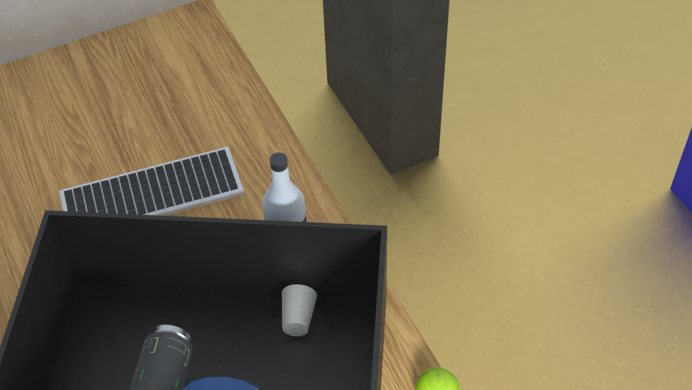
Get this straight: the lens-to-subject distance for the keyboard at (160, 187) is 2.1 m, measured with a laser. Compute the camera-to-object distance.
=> That's 2.1 m.
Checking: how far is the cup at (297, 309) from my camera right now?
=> The camera is 1.8 m from the cup at (297, 309).
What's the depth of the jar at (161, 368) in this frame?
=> Depth: 1.7 m.
